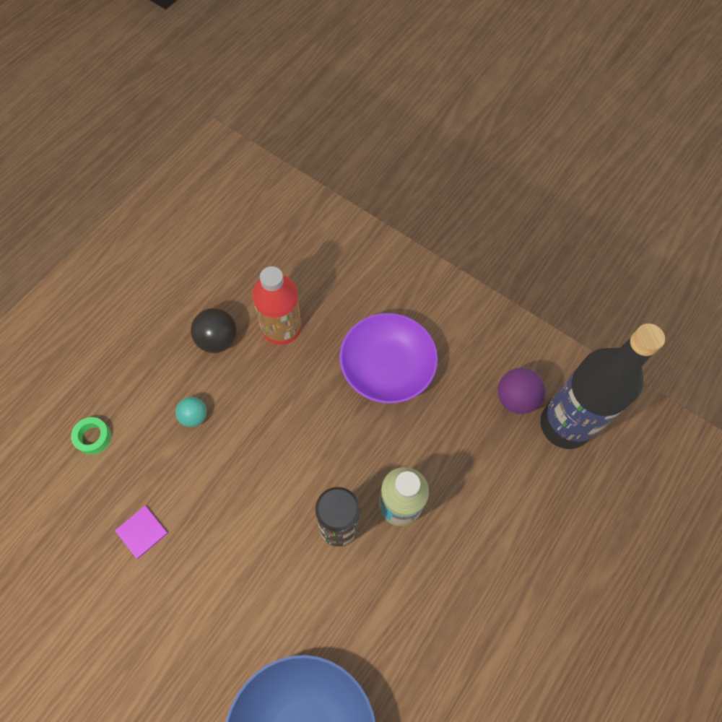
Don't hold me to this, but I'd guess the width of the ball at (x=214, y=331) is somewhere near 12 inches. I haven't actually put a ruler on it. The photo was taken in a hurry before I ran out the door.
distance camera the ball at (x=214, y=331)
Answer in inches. 38.4 inches
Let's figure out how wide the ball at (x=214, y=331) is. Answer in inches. 2.5 inches
